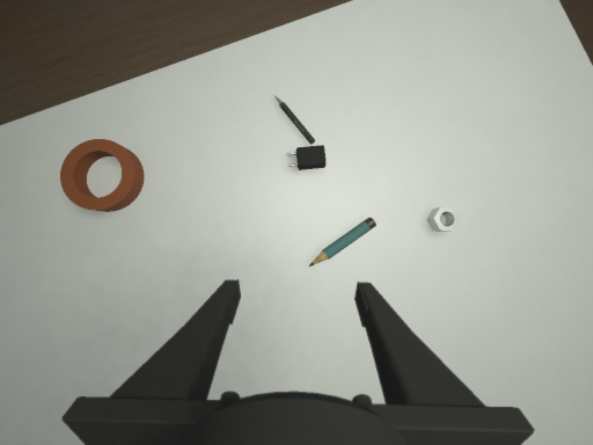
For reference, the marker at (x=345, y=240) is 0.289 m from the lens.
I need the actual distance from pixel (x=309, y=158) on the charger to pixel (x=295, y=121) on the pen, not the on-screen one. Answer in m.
0.059 m
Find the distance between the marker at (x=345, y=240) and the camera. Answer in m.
0.289 m
